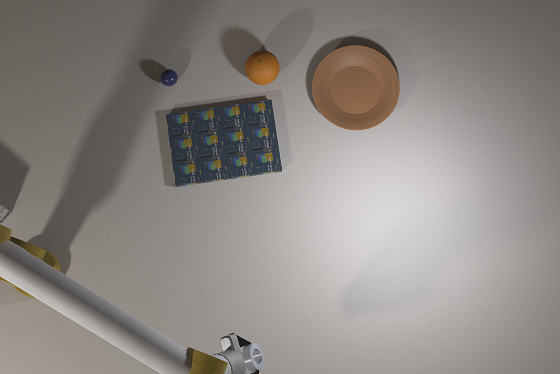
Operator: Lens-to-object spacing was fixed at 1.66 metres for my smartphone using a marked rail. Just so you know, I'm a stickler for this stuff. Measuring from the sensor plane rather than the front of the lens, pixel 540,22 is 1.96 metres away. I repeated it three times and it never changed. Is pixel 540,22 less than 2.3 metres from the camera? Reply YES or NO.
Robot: YES
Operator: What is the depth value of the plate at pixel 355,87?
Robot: 1.94 metres
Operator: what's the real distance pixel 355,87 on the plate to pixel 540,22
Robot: 0.33 metres
